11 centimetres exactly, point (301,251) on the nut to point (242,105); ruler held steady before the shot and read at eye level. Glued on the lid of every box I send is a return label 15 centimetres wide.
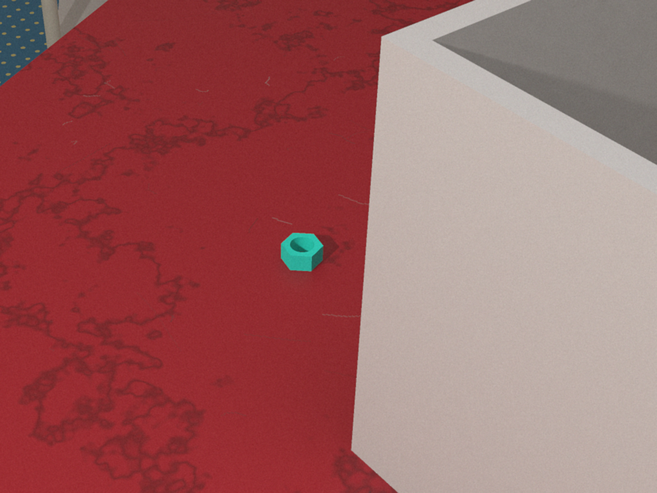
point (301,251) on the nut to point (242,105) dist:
11 centimetres.
